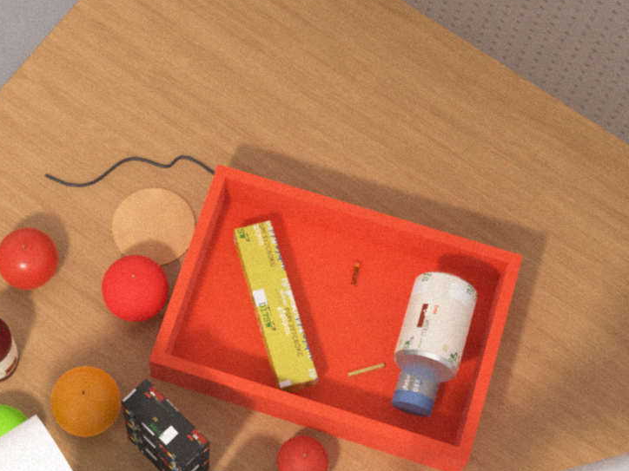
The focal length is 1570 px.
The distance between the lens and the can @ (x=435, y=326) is 1.78 m.
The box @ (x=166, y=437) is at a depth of 1.68 m.
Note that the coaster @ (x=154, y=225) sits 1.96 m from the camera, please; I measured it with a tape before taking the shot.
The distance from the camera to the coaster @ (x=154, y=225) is 1.96 m.
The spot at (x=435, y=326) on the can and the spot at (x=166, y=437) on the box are 0.34 m apart.
